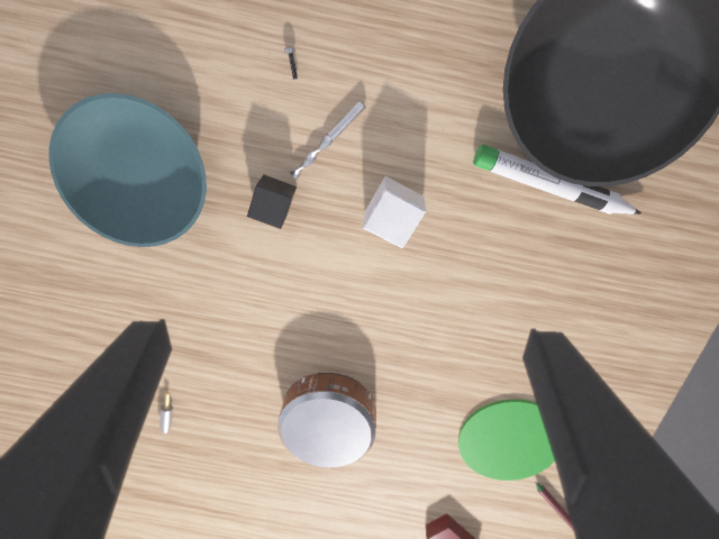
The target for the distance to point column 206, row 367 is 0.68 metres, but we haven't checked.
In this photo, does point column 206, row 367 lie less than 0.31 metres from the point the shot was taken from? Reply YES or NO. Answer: NO
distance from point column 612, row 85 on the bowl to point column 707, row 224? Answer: 0.133 metres
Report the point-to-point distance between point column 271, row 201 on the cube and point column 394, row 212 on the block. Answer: 0.088 metres
